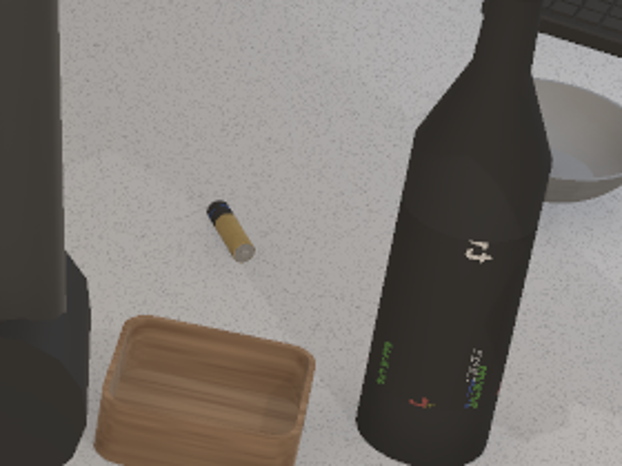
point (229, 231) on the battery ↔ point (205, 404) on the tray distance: 0.18 m
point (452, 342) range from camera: 1.73 m
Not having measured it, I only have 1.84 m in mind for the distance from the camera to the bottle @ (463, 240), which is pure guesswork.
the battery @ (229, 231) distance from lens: 1.93 m
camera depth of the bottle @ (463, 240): 1.69 m
